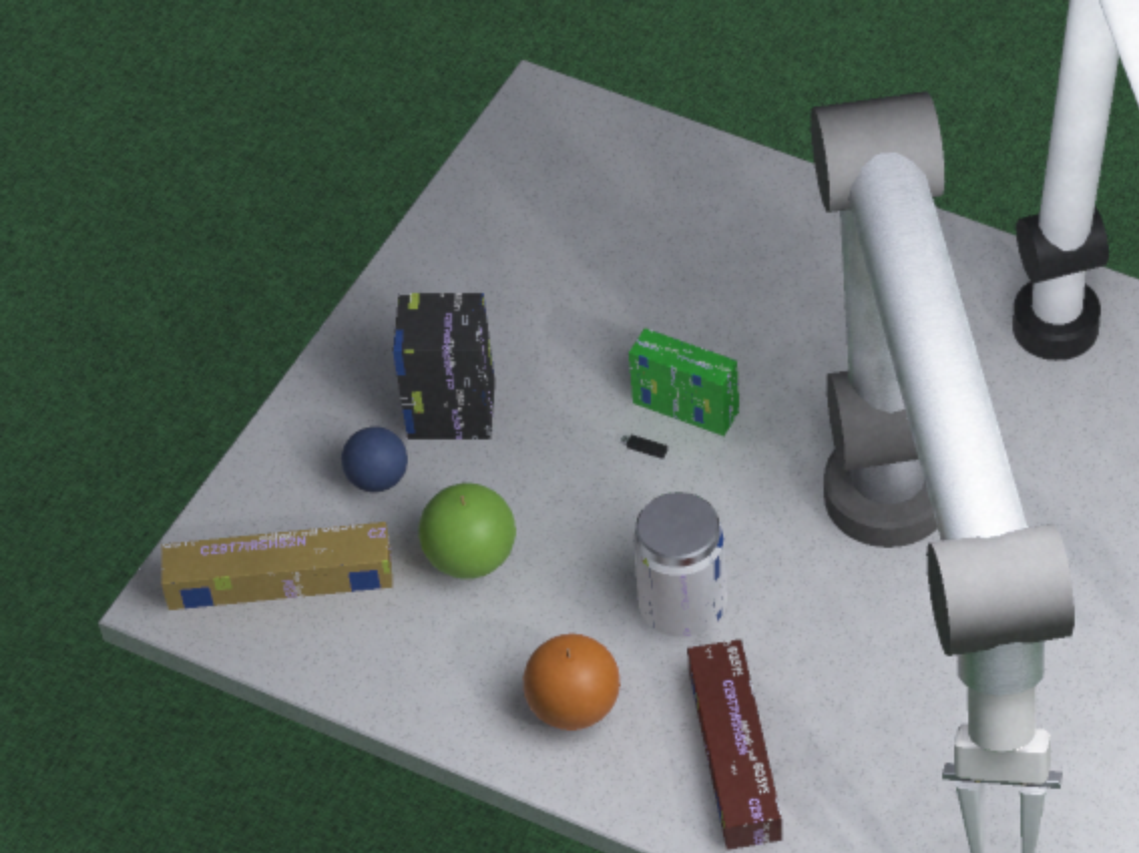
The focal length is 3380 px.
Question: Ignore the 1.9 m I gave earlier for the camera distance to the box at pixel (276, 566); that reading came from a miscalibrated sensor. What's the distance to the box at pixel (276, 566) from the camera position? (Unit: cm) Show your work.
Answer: Actual size ≈ 19.1 cm
Edges: (160, 577), (390, 554)
Size in pixels = √((390 − 160)² + (577 − 554)²) = 231 px
Distance from the camera = focal length × actual size / size in pixels = 3380 × 19.1 / 231 = 279.5 cm
